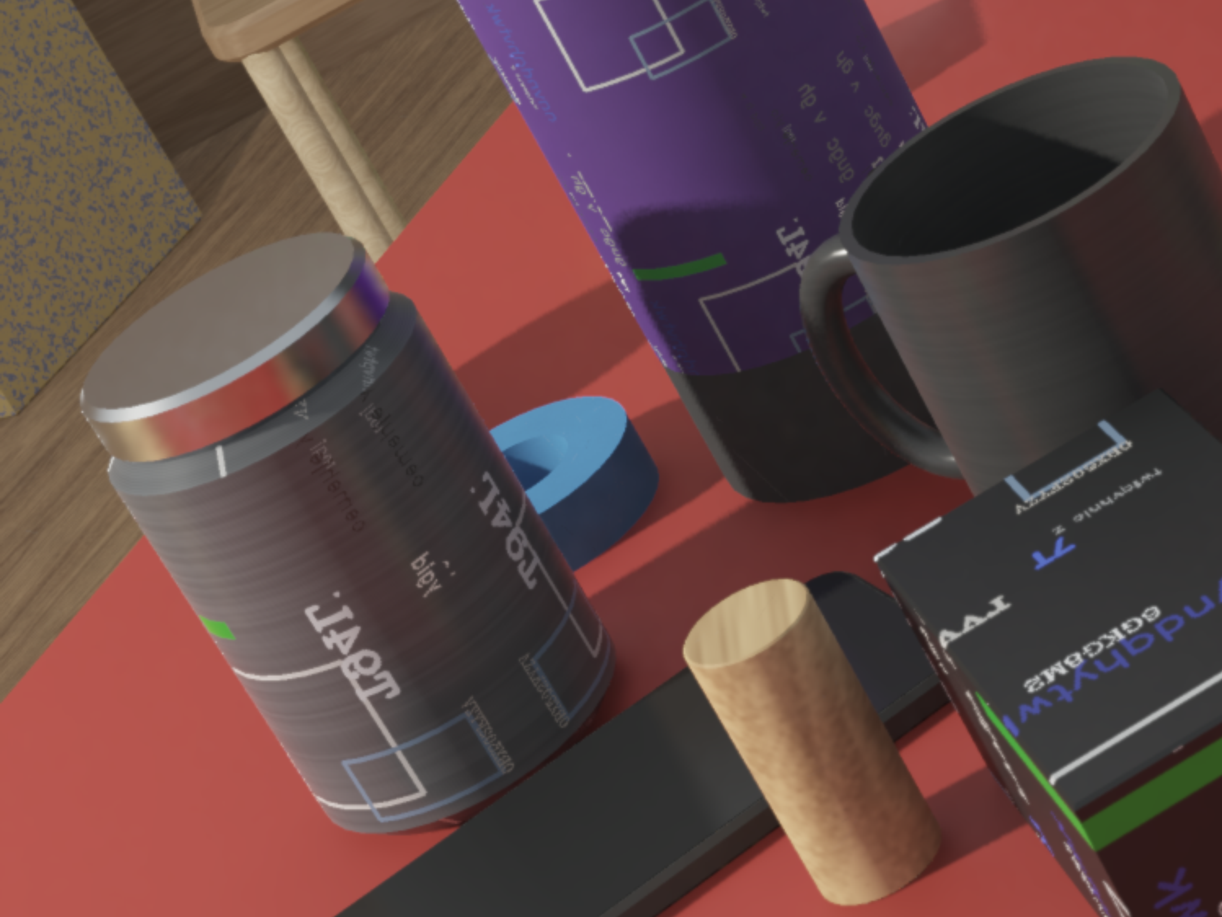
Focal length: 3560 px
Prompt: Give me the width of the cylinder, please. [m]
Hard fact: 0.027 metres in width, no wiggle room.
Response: 0.027 metres.

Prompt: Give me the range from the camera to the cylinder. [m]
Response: 0.698 metres.

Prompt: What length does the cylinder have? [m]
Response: 0.068 metres.

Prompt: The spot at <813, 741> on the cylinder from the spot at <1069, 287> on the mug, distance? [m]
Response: 0.105 metres.

